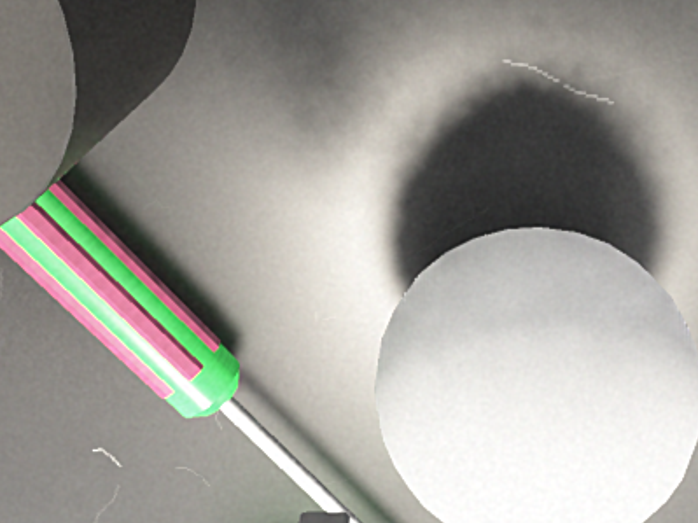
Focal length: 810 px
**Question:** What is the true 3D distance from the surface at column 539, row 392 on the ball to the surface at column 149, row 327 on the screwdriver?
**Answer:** A straight line from the surface at column 539, row 392 on the ball to the surface at column 149, row 327 on the screwdriver would be 82 mm long.

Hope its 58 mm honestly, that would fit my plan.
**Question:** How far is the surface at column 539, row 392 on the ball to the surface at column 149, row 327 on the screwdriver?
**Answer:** Measured point to point, the surface at column 539, row 392 on the ball and the surface at column 149, row 327 on the screwdriver are 82 mm apart.

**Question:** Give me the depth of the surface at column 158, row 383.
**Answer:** The range from the camera to the surface at column 158, row 383 is 168 mm.

